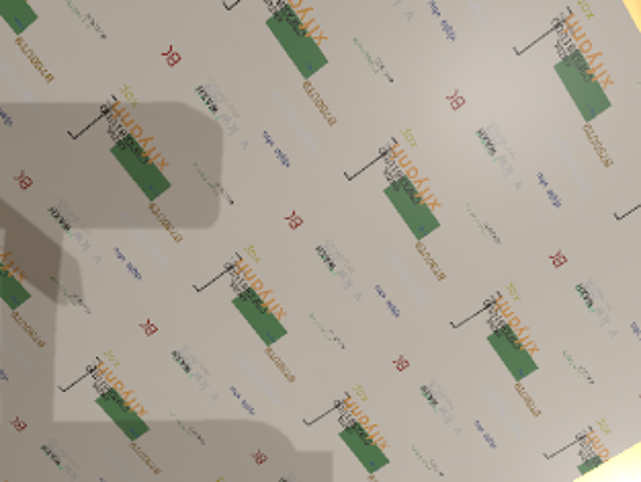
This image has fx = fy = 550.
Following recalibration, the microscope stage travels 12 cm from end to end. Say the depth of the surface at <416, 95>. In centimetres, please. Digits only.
14
